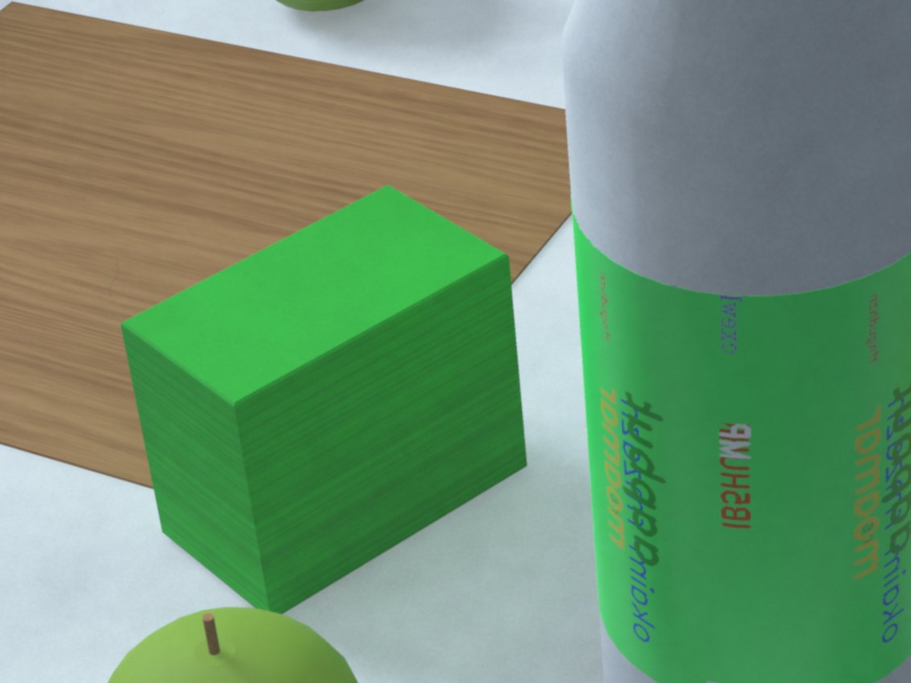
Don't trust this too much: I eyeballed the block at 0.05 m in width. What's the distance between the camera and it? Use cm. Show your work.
Actual span ≈ 10.7 cm
Opposite edges: (155, 492), (513, 307)
Span in the image = √((513 - 155)² + (492 - 307)²) = 403 px
Focal length ≈ 2490 px
Distance from the camera = focal length × actual span / span in the image = 2490 × 10.7 / 403 = 66.1 cm
